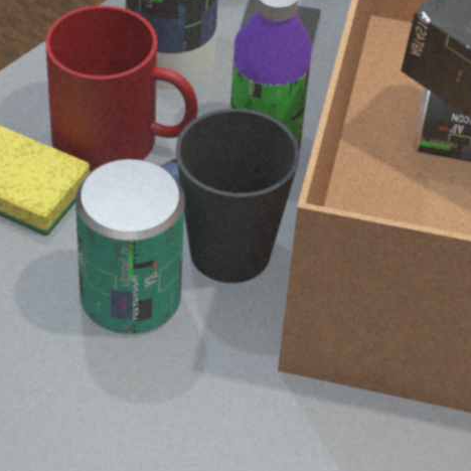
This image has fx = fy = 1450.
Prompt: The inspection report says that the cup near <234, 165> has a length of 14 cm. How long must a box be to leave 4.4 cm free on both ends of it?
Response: 22.8 cm

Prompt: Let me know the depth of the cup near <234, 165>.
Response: 119.5 cm

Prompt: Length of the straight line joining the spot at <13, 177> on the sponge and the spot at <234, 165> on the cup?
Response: 19.2 cm

